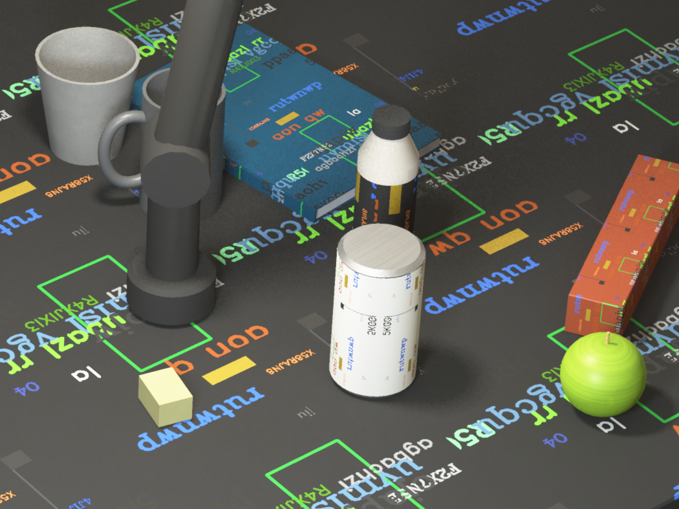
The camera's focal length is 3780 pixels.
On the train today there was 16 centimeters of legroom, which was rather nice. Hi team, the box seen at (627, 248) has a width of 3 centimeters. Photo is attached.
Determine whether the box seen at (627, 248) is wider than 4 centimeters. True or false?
False.
